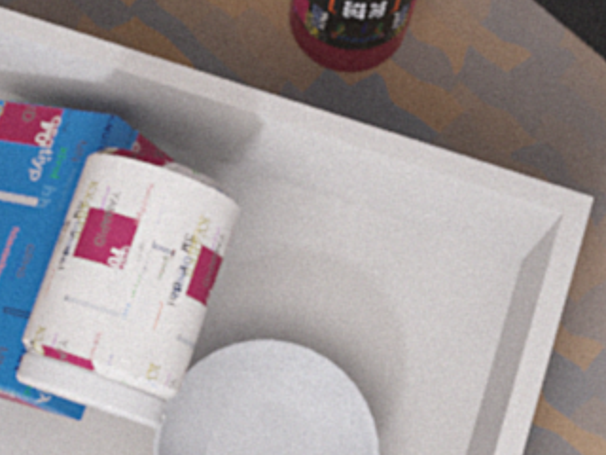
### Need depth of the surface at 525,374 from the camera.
783mm.

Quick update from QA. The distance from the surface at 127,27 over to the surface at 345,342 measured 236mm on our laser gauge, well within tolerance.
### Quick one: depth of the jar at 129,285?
719mm.

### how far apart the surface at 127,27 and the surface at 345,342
236mm.

